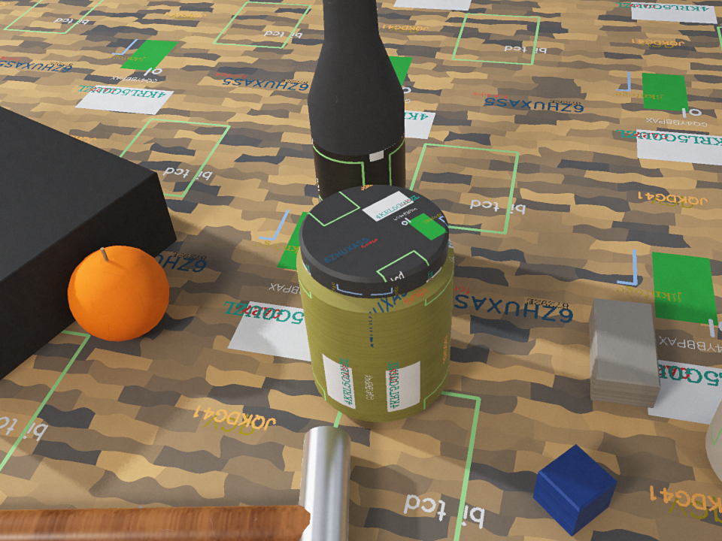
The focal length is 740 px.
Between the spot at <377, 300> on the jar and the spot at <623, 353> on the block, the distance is 17 cm.
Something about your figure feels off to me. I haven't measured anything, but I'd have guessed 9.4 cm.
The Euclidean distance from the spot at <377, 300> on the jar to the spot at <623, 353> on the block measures 17 cm.
